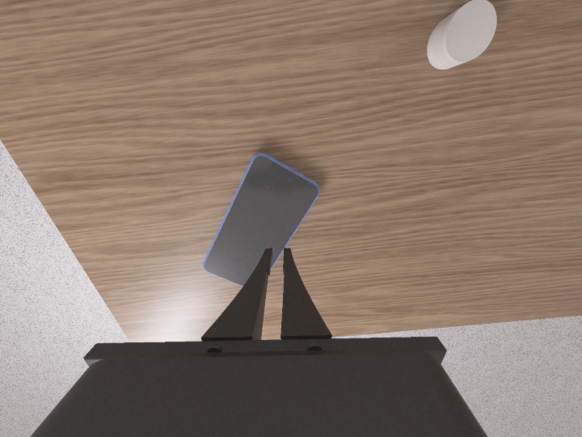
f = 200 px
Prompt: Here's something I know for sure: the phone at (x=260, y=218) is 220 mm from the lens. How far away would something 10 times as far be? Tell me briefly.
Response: That comes to 2200 mm.

